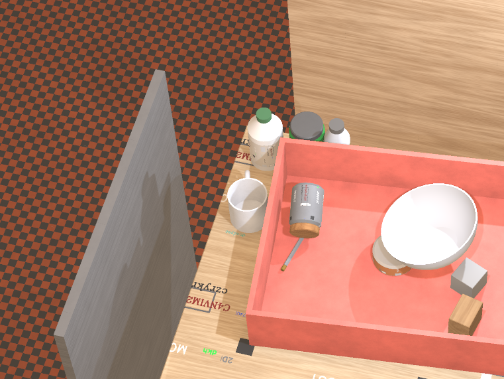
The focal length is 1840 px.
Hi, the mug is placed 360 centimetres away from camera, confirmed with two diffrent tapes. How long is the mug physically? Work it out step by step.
Distance = 360.0 cm (as stated)
Edges: (245, 171), (251, 232)
Size in pixels = √((251 − 245)² + (232 − 171)²) = 61 px
True size = distance × size in pixels / focal length = 360.0 × 61 / 1840 = 11.9 cm
